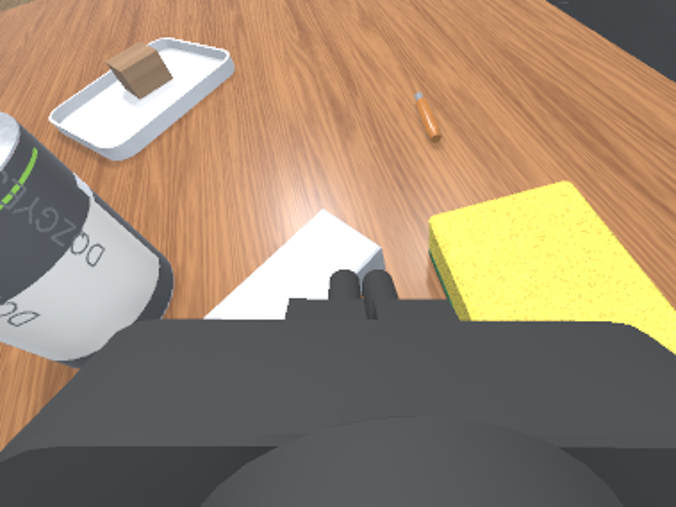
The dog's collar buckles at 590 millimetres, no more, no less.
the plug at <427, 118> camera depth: 234 millimetres
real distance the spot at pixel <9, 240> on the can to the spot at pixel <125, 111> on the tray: 250 millimetres
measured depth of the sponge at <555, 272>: 142 millimetres
